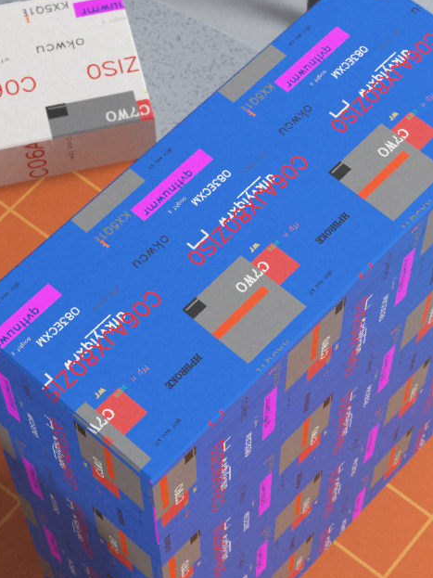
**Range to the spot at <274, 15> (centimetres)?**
Around 179.9 cm.

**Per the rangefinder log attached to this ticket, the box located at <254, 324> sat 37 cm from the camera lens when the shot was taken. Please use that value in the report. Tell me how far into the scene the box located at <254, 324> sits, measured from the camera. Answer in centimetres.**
37 cm.

